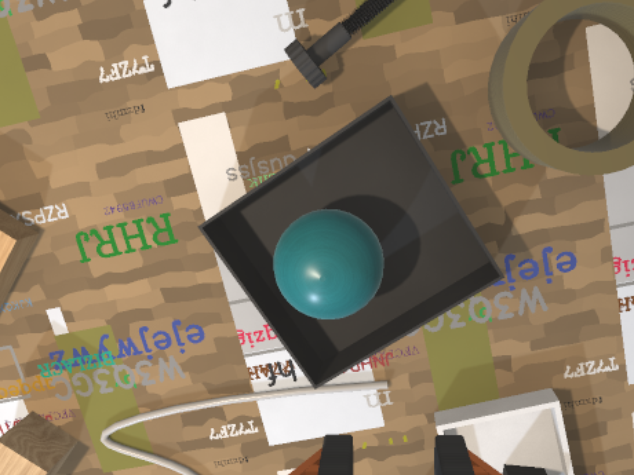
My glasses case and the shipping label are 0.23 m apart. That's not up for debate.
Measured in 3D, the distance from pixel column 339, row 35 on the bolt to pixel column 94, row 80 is 0.16 m.
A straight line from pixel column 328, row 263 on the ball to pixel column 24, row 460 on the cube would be 0.26 m long.
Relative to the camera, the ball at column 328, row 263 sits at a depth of 0.31 m.
